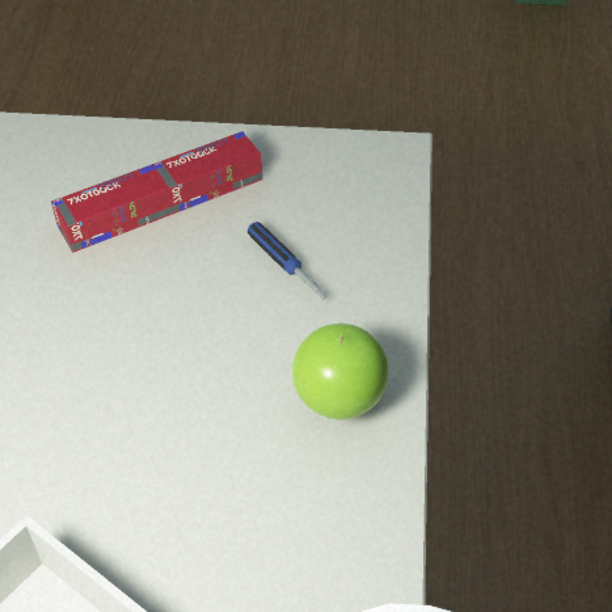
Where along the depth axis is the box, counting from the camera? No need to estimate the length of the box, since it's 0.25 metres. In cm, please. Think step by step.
Actual size = 25.0 cm (from the question)
Edge pixels: (59, 227), (259, 152)
Size in pixels = √((259 − 59)² + (227 − 152)²) = 214 px
Focal length ≈ 1090 px
Distance from the camera = focal length × actual size ÷ size in pixels = 1090 × 25.0 ÷ 214 = 127.3 cm
